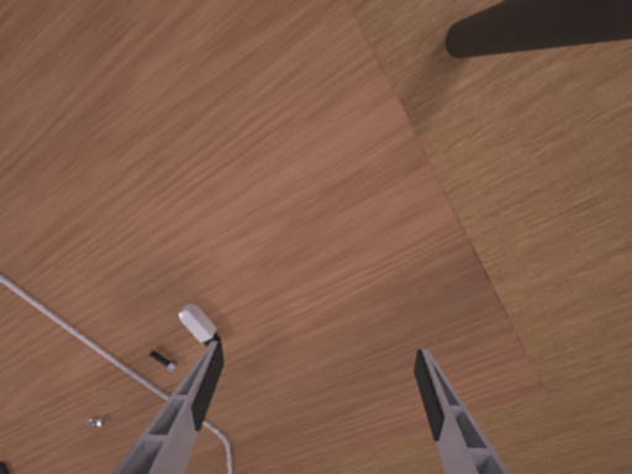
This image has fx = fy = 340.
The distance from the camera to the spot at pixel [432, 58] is 922 millimeters.
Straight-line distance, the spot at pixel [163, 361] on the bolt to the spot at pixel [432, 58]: 951 millimeters.
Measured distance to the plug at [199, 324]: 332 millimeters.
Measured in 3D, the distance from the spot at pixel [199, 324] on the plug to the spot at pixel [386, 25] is 884 millimeters.
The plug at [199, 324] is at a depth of 332 millimeters.
